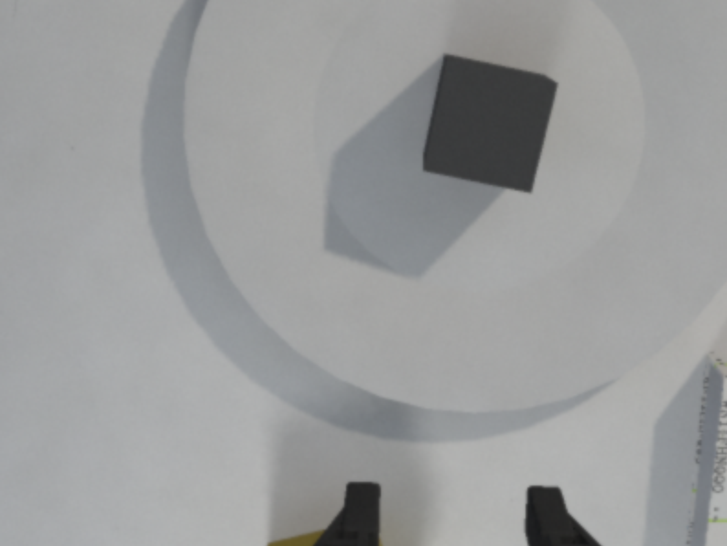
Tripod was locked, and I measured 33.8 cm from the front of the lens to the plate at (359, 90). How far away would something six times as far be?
It works out to 202.8 cm.
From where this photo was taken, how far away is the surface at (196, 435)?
38.1 cm from the camera.
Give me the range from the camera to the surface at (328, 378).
The depth is 37.1 cm.
